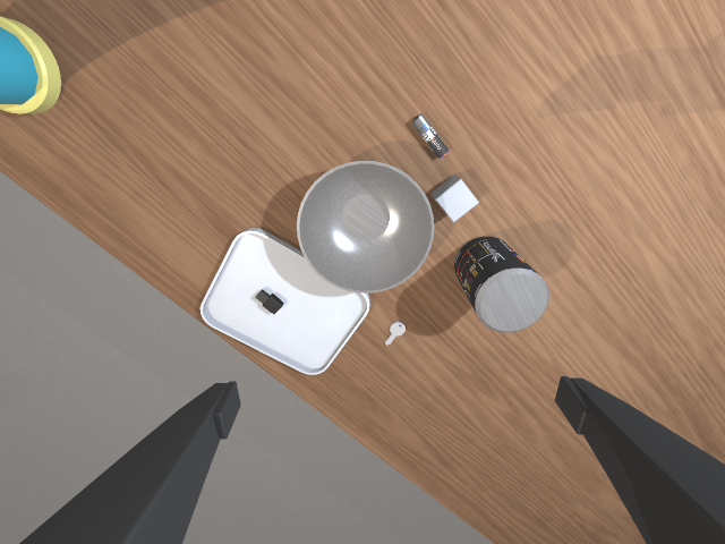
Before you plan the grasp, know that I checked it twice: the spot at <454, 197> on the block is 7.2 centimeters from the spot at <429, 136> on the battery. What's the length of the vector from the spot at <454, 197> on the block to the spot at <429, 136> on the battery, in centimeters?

7.2 centimeters

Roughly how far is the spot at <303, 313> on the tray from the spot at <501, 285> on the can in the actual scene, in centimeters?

26.7 centimeters

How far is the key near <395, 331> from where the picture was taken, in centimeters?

50.3 centimeters

